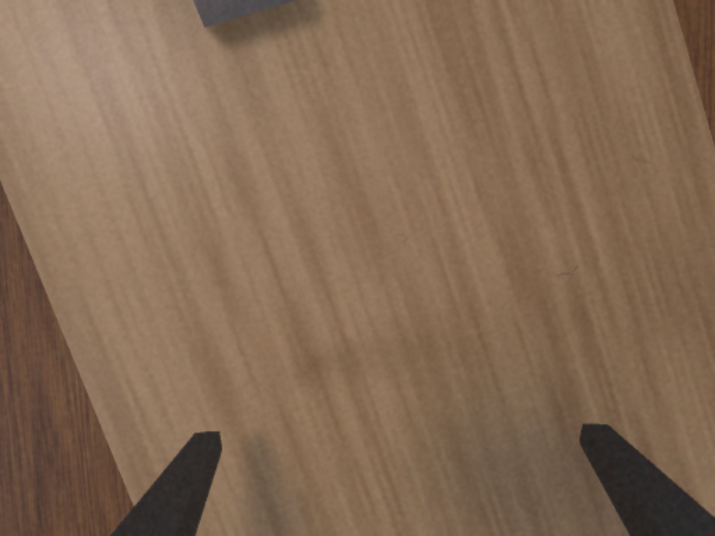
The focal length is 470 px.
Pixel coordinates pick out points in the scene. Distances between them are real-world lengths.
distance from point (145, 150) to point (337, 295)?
72 millimeters
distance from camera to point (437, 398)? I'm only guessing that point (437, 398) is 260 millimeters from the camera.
156 millimeters
